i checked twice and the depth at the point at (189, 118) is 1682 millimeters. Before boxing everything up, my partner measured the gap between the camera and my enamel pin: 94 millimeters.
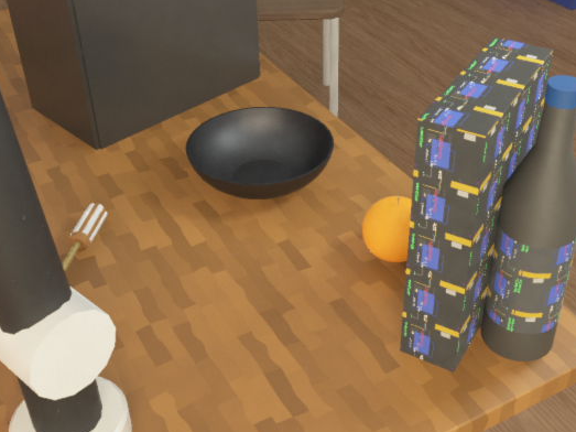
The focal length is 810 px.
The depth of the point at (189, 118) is 1682 millimeters.
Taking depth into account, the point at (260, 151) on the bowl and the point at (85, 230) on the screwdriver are 387 millimeters apart.
